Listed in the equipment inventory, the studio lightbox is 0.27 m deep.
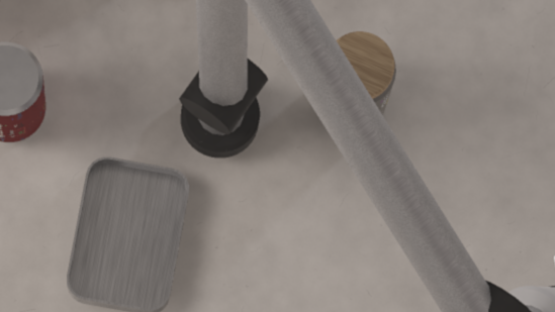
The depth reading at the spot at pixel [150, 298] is 3.23 m.
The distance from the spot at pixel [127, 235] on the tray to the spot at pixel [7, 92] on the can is 0.19 m.
